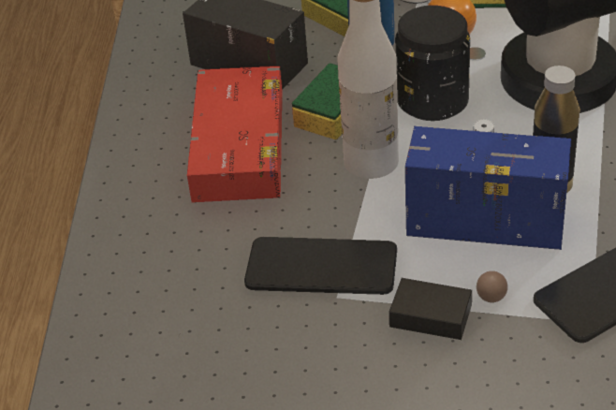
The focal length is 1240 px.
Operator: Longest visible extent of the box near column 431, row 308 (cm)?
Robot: I'd say 7.2 cm.
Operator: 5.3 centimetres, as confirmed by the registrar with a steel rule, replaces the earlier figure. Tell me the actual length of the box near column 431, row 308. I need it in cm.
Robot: 5.3 cm, going by the figure you gave.
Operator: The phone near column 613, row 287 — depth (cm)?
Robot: It's 88 cm away.
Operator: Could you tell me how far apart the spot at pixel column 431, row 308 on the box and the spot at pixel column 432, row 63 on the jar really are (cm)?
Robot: 22.8 cm
